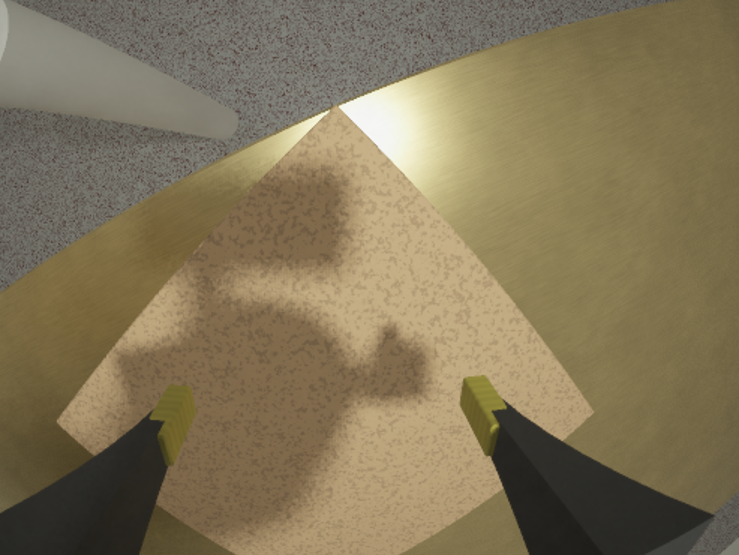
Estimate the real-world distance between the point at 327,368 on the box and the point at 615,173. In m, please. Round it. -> 0.24
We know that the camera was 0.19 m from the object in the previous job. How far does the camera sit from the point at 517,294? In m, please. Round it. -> 0.27
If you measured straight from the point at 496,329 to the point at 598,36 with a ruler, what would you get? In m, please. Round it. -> 0.23
